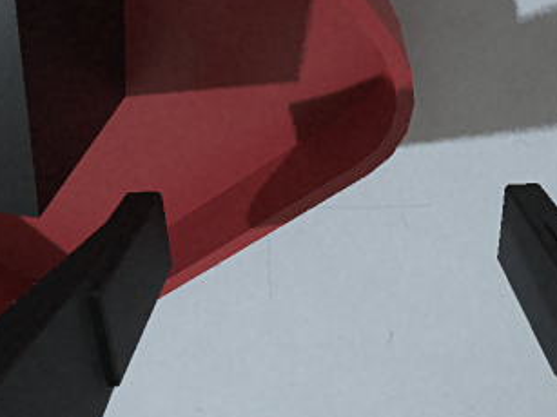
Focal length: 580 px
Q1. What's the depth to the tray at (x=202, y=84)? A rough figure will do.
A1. 15 centimeters.

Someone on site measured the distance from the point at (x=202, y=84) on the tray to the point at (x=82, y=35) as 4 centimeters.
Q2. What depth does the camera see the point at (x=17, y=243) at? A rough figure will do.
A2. 20 centimeters.

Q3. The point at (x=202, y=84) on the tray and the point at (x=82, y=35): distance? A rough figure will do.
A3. 4 centimeters.

